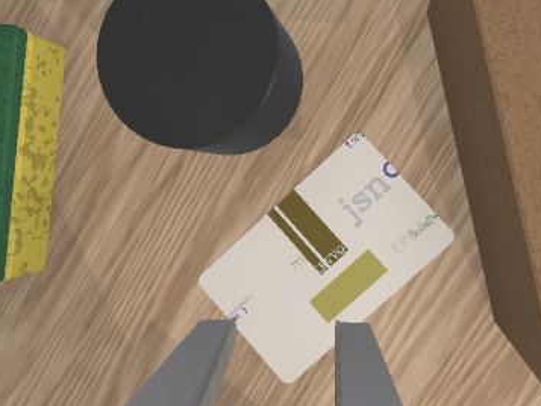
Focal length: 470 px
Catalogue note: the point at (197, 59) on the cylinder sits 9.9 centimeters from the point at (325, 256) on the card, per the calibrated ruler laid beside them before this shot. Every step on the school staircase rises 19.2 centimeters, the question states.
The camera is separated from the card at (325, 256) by 21.1 centimeters.
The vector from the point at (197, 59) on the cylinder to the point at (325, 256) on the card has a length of 9.9 centimeters.
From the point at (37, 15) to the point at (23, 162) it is 7.6 centimeters.
